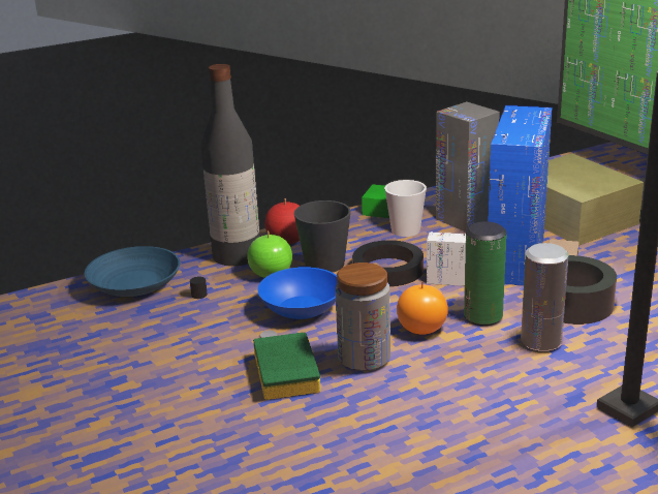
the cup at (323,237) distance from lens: 1.47 m
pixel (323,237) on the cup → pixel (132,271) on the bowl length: 0.3 m
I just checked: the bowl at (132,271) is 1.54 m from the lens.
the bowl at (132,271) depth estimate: 1.54 m
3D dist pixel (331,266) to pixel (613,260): 0.43 m
